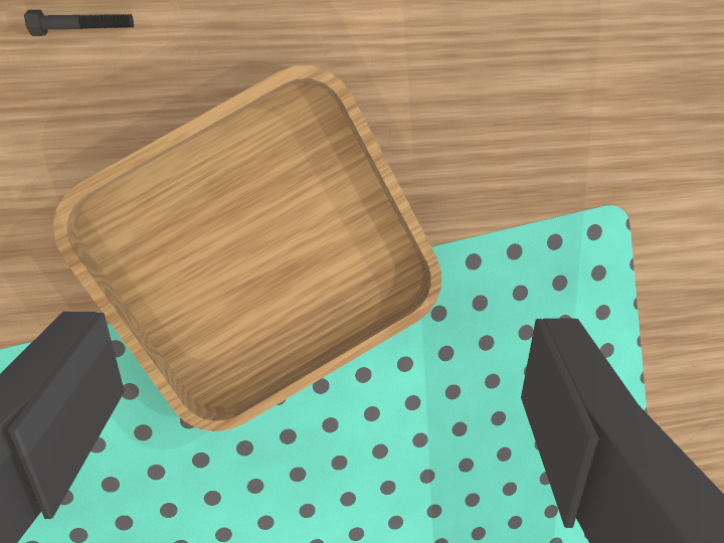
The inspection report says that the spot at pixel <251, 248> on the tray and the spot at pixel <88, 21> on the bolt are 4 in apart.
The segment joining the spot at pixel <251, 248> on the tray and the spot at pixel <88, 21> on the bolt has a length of 4 in.
